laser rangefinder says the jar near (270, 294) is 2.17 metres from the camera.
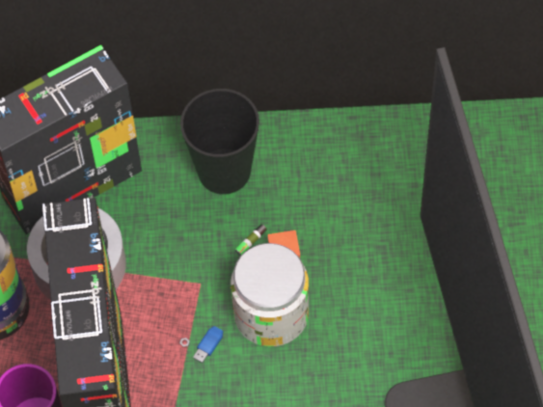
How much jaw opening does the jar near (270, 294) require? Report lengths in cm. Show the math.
Depth = 217.0 cm (given)
Edge pixels: (231, 294), (308, 294)
Span in pixels = 308 - 231 = 77 px
Focal length: about 1910 px
Physical span = depth * span in pixels / focal length = 217.0 * 77 / 1910 = 8.7 cm
